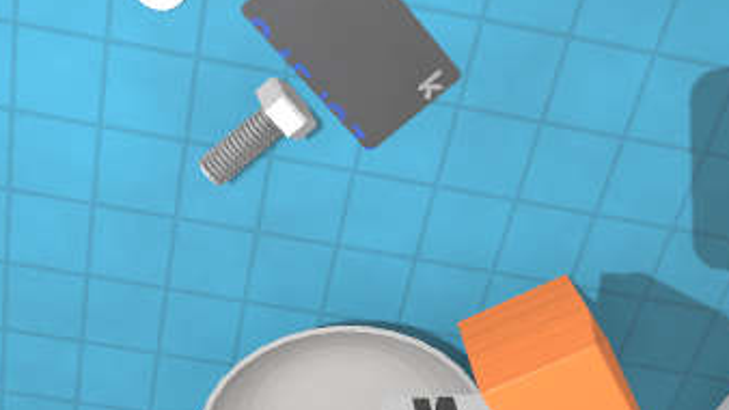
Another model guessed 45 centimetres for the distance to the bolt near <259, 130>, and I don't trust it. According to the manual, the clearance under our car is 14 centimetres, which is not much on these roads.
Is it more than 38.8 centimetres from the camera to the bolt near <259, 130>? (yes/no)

No.

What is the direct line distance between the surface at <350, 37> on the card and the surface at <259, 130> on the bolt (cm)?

5.6

